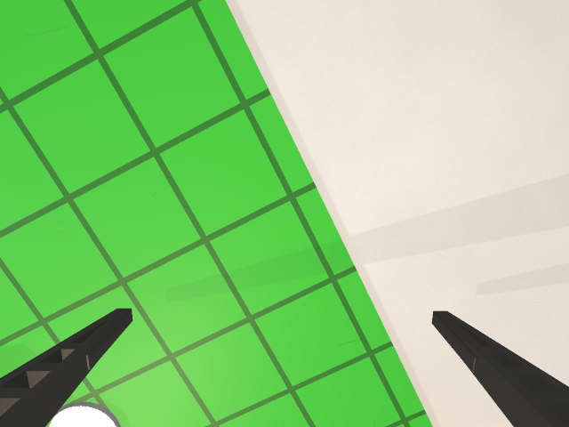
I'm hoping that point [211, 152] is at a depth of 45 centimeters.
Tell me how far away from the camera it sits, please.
approximately 9 centimeters
